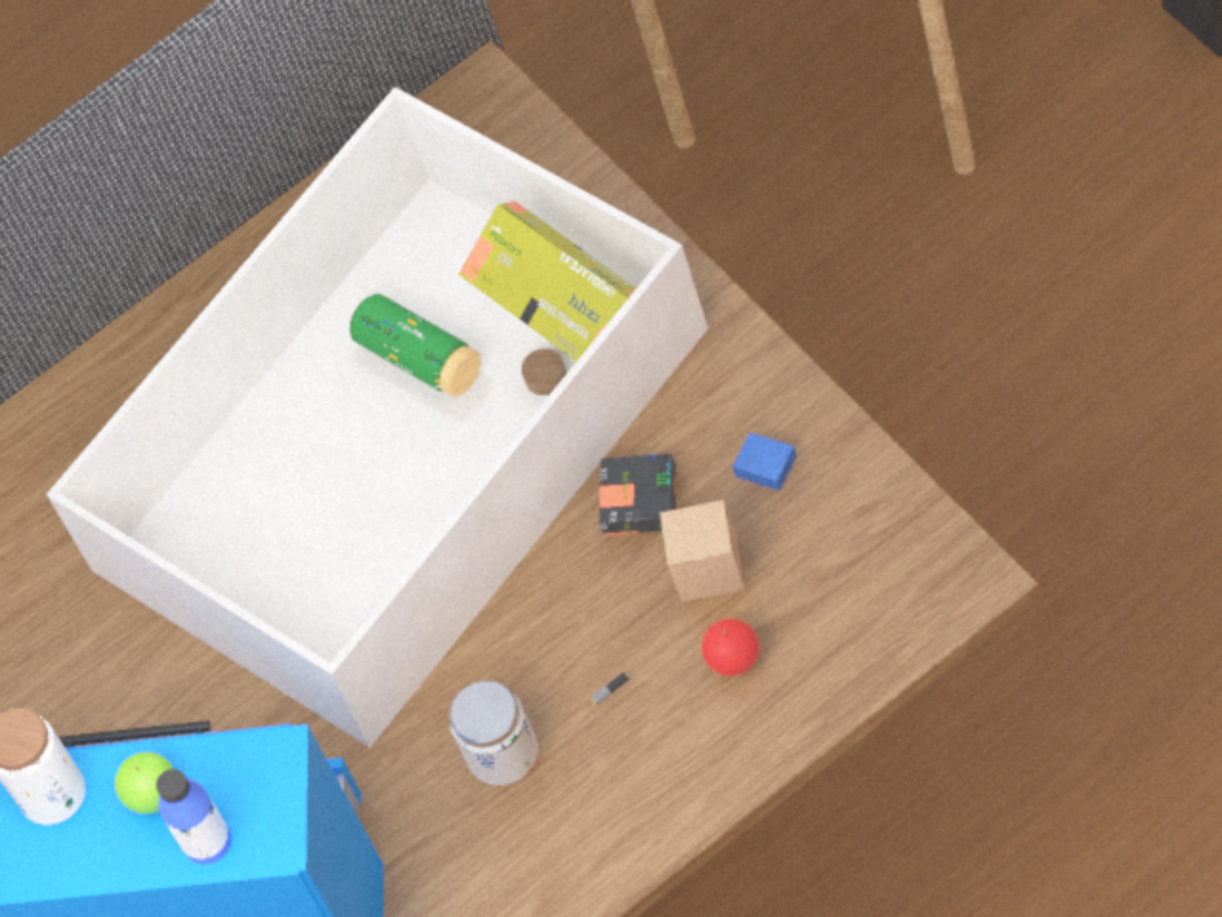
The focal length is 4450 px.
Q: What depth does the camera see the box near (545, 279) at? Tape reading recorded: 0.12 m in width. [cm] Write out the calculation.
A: True span ≈ 12.0 cm, as given
Endpoints: (517, 315), (570, 241)
Span in the image = √((570 − 517)² + (315 − 241)²) = 91 px
Depth = focal length × true span / span in the image = 4450 × 12.0 / 91 = 586.8 cm
